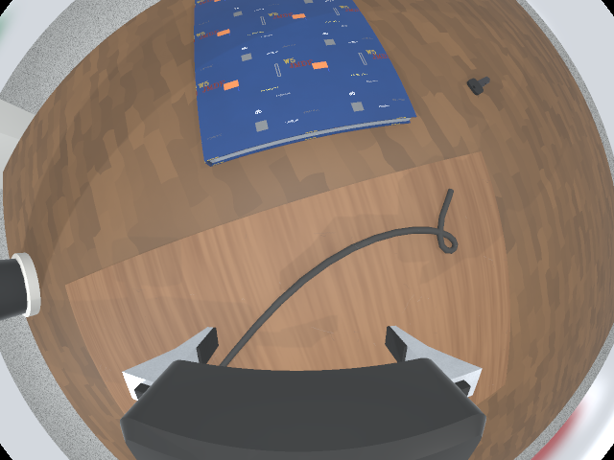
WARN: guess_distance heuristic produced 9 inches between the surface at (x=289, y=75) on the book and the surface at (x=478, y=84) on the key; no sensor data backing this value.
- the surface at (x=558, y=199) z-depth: 6.8 inches
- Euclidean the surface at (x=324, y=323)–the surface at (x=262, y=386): 4.9 inches
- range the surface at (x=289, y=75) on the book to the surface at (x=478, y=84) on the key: 7.8 inches
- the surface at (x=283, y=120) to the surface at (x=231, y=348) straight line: 6.8 inches
